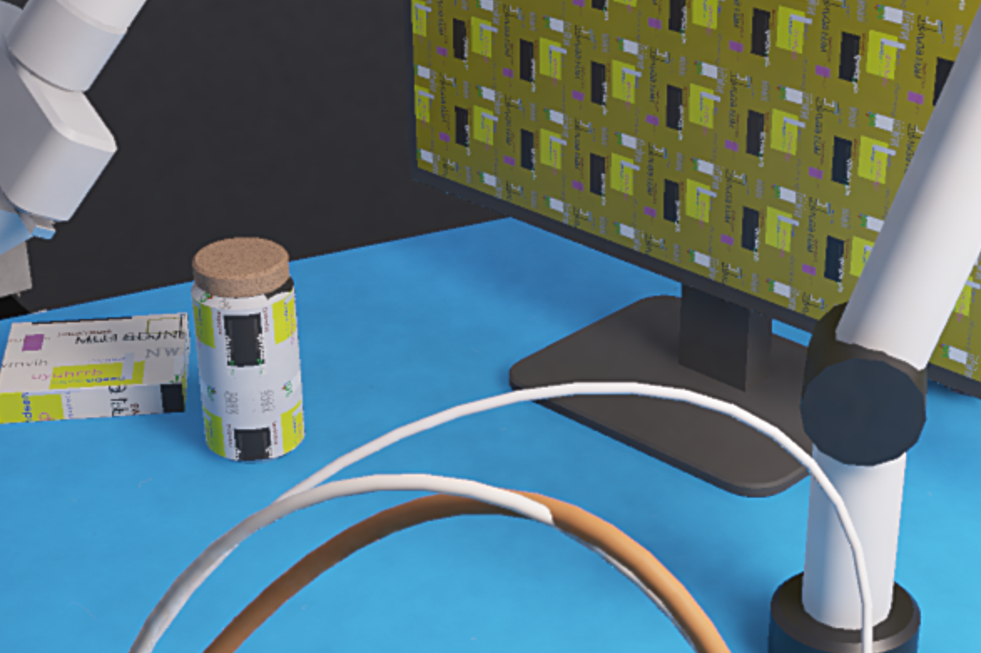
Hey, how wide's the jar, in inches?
2.4 in.
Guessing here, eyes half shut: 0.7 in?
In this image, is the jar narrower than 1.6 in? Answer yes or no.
No.
